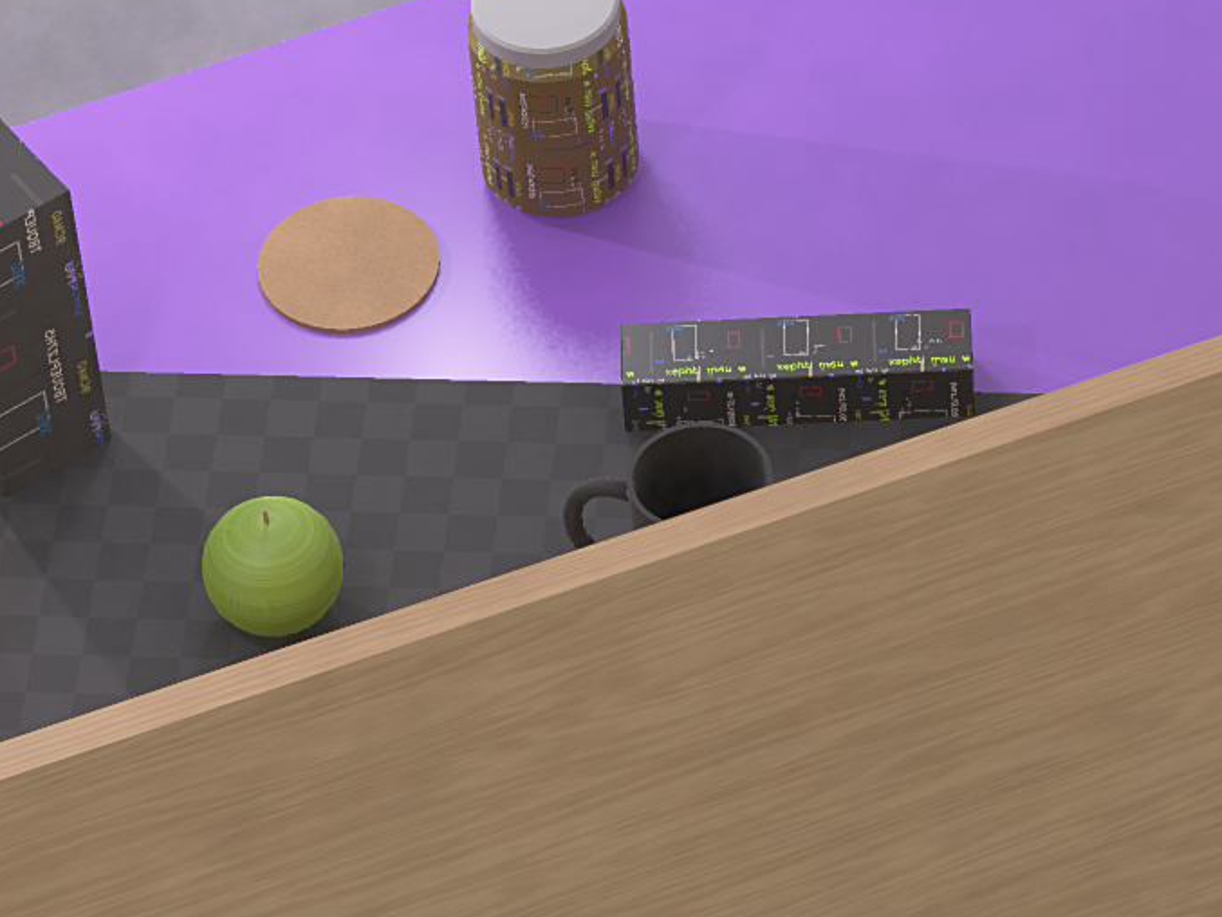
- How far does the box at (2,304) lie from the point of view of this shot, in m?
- 3.96 m
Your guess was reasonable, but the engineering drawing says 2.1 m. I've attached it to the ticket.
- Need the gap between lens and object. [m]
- 2.1 m
